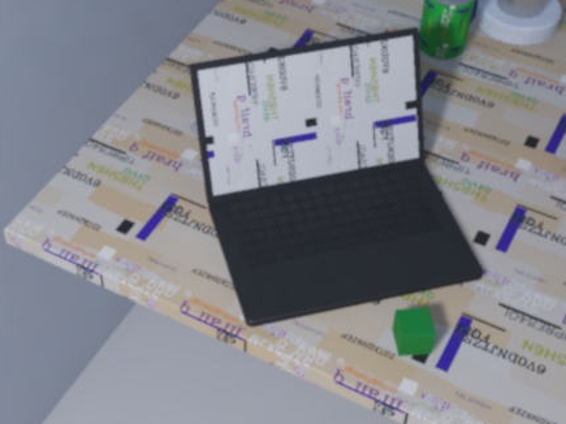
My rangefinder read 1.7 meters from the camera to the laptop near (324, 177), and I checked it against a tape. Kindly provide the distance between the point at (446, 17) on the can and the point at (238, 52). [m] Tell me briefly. Straight line: 0.4 meters.
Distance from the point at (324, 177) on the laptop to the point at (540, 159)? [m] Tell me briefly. 0.4 meters
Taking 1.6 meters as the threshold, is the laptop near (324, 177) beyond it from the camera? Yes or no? Yes.
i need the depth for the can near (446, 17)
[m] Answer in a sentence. The camera is 1.9 meters from the can near (446, 17).
